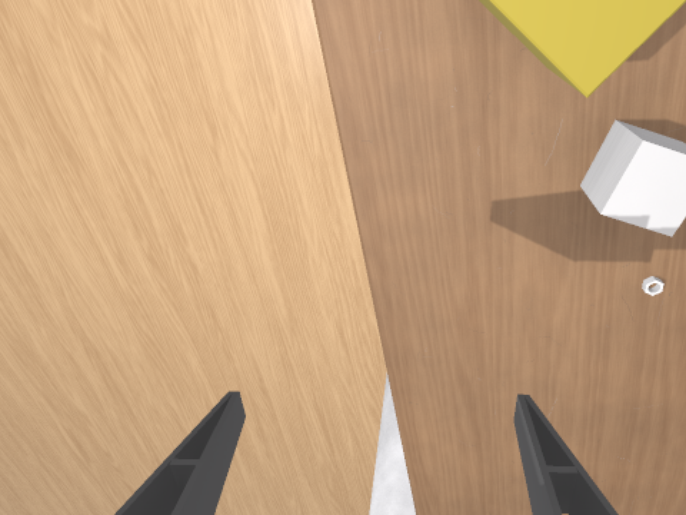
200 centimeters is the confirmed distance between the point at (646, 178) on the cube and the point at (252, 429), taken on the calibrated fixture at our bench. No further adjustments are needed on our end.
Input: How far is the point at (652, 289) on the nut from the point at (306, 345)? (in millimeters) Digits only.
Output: 1477
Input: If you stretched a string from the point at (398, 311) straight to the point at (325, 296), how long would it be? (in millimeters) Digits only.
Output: 1230
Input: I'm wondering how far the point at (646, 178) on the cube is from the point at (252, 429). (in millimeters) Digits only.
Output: 2000
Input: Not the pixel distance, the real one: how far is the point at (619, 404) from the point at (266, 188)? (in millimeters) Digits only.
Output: 1204
